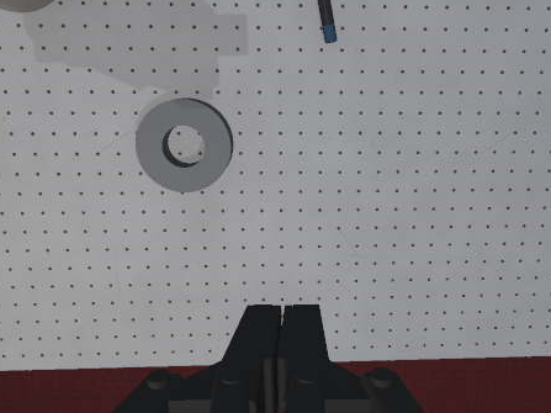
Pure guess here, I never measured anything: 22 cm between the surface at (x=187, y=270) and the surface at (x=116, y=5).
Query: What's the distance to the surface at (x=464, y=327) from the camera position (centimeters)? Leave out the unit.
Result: 40.7
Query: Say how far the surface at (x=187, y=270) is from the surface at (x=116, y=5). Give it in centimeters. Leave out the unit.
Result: 21.5
